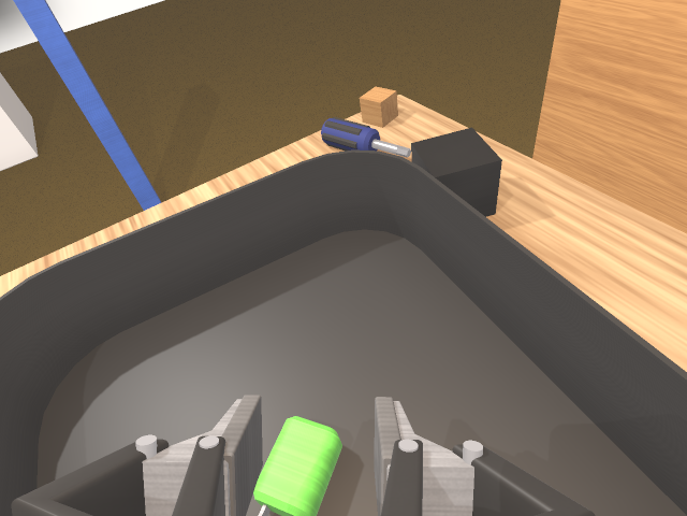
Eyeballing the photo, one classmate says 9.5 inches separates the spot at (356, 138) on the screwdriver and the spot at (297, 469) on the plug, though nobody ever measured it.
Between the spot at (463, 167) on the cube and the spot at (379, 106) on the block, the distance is 6 inches.
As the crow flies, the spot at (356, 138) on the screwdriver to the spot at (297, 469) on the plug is 10.4 inches.
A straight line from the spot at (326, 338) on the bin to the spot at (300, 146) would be 8.7 inches long.
